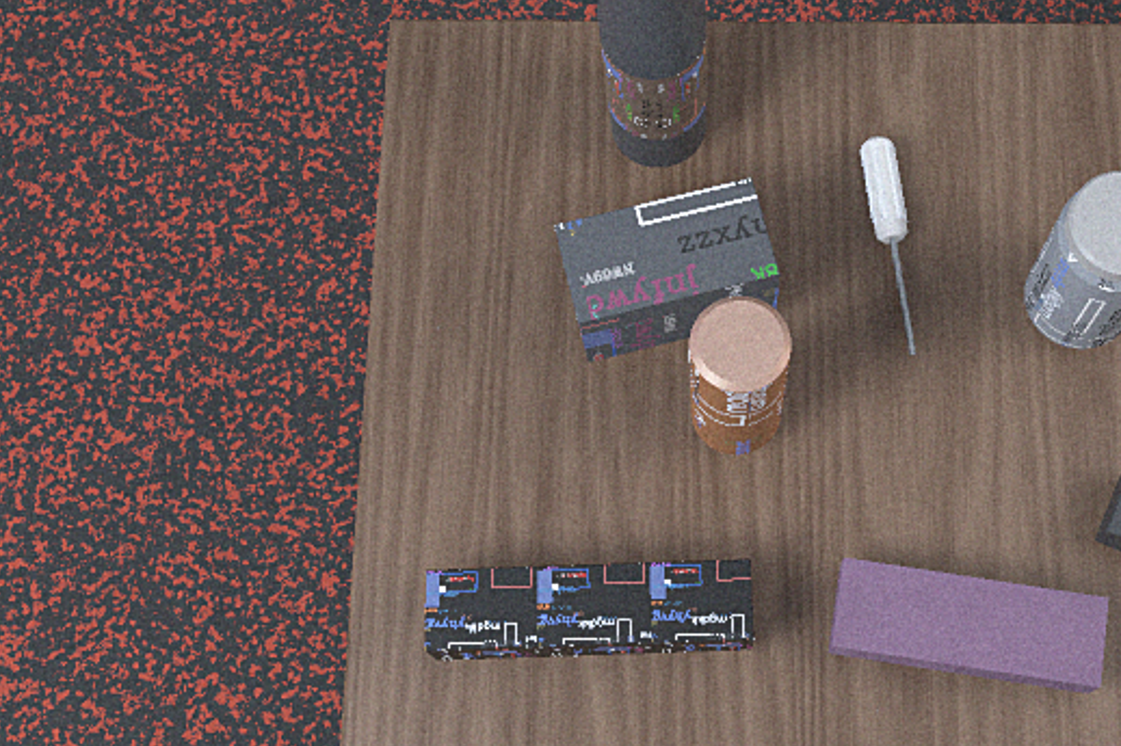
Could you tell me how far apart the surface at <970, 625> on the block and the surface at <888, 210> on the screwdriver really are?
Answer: 257 millimeters.
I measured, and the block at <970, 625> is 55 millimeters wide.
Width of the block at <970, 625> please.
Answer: 55 millimeters.
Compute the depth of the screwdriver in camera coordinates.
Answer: 997 millimeters.
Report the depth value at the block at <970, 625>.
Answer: 919 millimeters.
